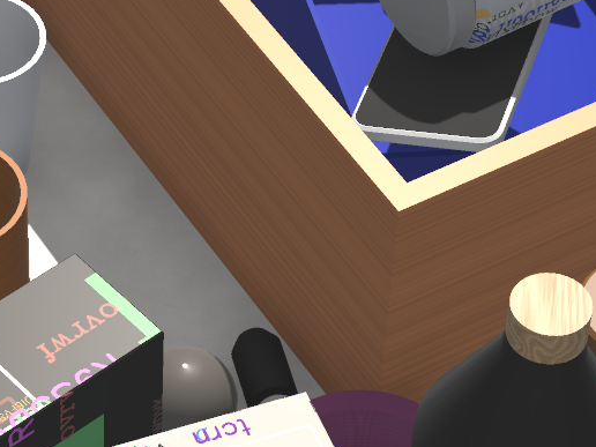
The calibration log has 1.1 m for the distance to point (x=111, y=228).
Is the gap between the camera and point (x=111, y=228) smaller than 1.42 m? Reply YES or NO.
YES.
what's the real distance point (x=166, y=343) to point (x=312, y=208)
Around 0.09 m.
